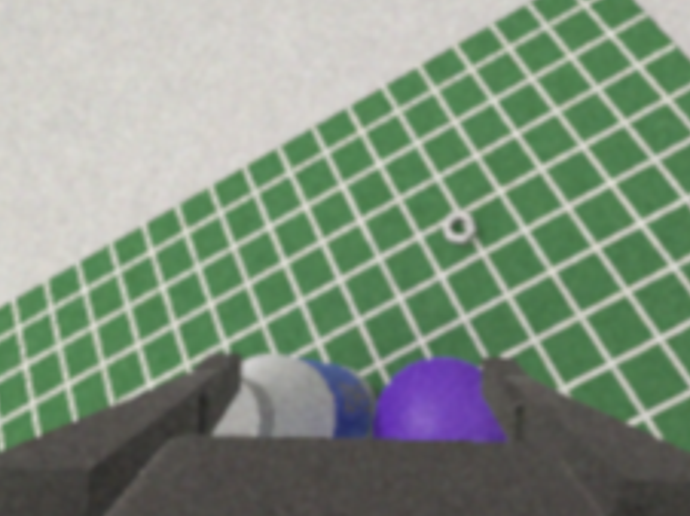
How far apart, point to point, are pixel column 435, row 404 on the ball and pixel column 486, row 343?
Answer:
It comes to 0.074 m.
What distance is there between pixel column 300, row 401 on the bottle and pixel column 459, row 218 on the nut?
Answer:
That's roughly 0.146 m.
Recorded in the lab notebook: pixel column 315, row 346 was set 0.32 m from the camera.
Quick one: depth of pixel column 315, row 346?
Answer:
0.32 m, going by the figure you gave.
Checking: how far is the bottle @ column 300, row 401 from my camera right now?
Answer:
Depth: 0.215 m.
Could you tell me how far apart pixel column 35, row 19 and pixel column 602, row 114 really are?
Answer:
1.82 m
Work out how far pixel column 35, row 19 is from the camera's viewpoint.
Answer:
1.632 m from the camera.
